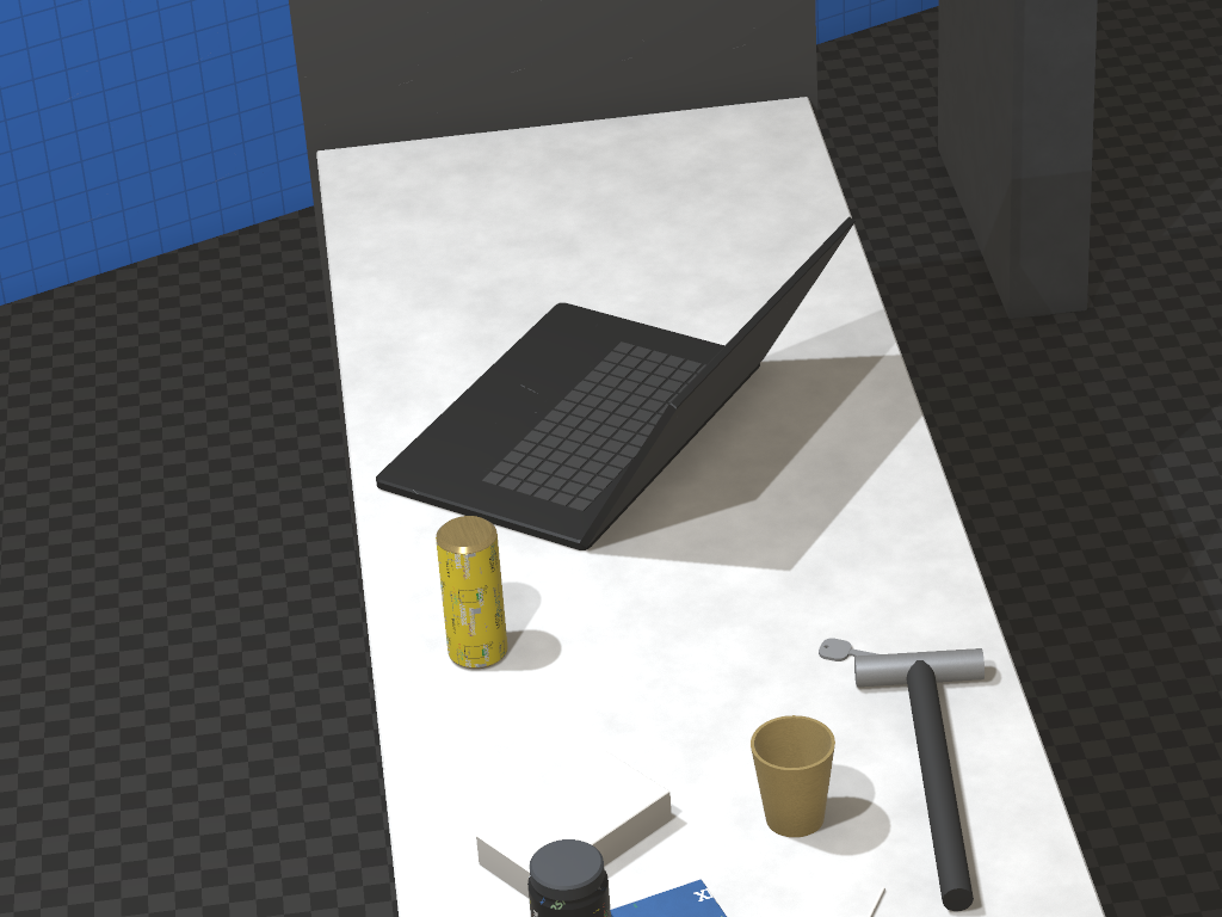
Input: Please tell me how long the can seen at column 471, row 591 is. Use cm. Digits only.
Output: 14
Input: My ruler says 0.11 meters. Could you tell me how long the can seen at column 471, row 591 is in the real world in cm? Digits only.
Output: 11
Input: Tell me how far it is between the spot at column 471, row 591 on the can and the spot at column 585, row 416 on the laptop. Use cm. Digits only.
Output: 31
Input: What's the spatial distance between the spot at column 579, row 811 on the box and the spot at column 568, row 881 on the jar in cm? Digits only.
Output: 19
